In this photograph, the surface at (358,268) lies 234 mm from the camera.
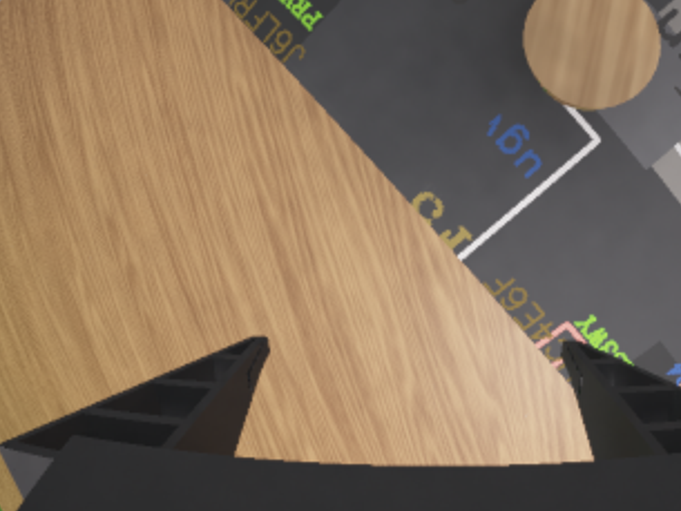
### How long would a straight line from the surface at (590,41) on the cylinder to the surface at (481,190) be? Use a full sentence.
The 3D distance between the surface at (590,41) on the cylinder and the surface at (481,190) comes to 77 mm.

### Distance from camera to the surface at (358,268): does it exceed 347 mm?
no

